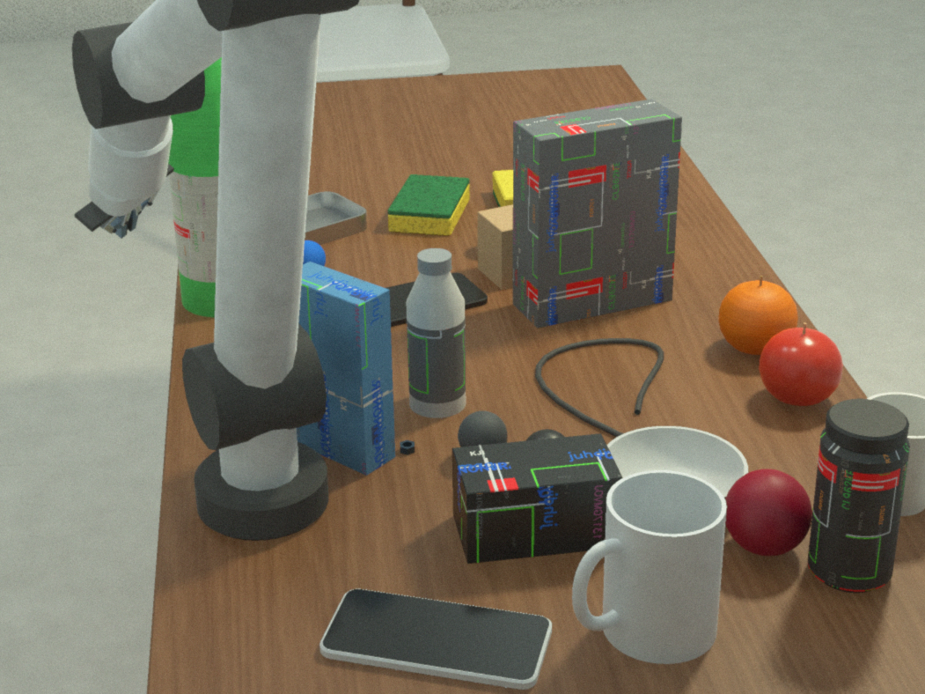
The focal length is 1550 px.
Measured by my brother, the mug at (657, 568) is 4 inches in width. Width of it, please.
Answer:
4 inches
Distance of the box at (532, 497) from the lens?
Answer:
around 47 inches
